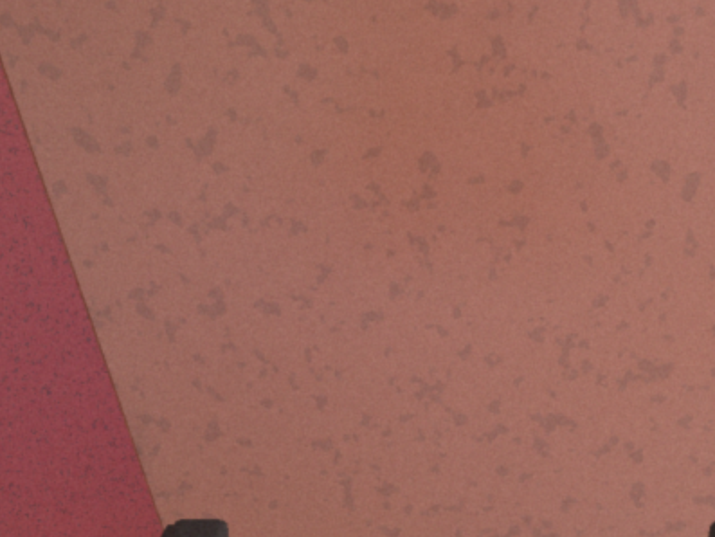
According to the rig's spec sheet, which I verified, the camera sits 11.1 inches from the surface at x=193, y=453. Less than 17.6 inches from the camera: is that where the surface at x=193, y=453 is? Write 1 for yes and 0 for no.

1

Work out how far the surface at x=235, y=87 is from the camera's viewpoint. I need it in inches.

9.3 inches.

